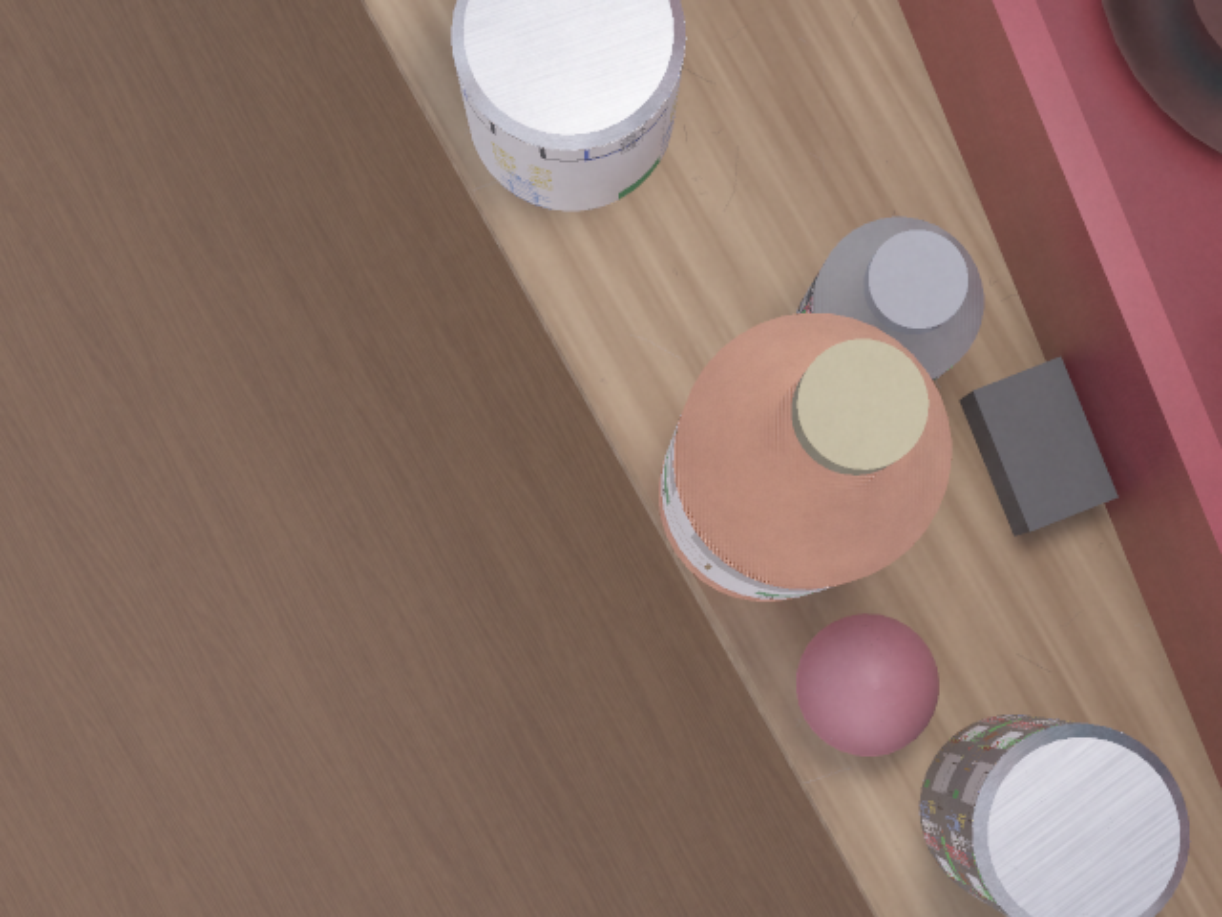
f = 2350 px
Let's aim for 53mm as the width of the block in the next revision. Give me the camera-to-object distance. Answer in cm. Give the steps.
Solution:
Real size ~ 3.9 cm
Endpoints: (986, 467), (1088, 426)
Size in pixels = sqrt((1088 - 986)**2 + (467 - 426)**2) = 110 px
Distance = focal length * real size / size in pixels = 2350 * 3.9 / 110 = 83.3 cm
